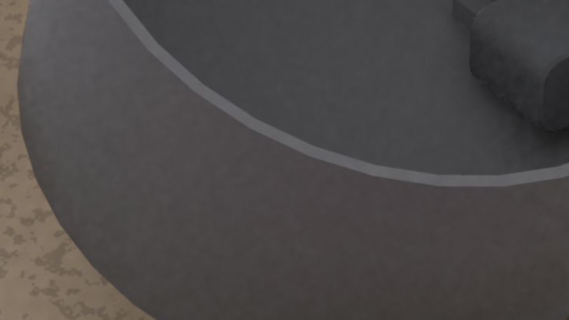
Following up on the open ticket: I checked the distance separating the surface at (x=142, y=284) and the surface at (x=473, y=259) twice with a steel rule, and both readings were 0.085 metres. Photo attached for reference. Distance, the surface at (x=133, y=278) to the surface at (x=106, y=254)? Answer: 0.009 metres
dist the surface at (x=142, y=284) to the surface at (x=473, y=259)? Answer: 0.085 metres
